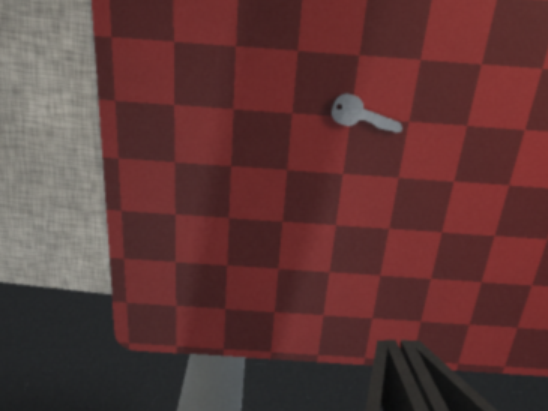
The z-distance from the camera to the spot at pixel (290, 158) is 0.36 m.
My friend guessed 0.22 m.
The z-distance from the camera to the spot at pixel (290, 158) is 0.36 m.
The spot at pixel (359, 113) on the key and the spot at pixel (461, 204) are 0.1 m apart.
